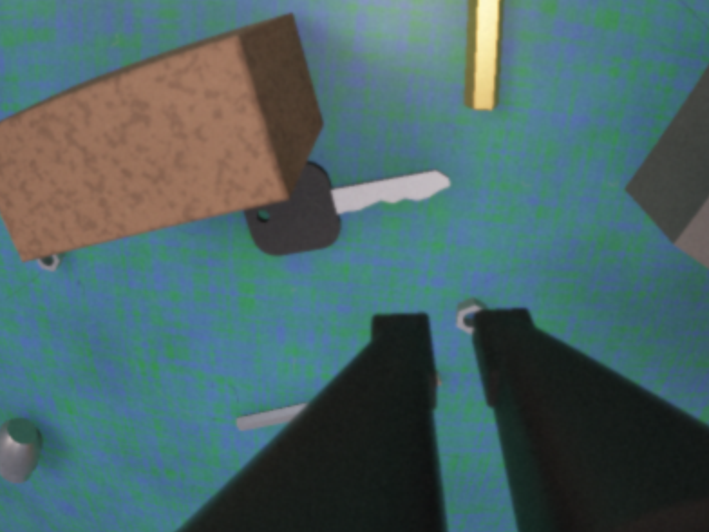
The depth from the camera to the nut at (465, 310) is 17.4 centimetres.
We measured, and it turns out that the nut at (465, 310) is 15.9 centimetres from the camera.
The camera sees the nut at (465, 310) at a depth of 15.9 centimetres.
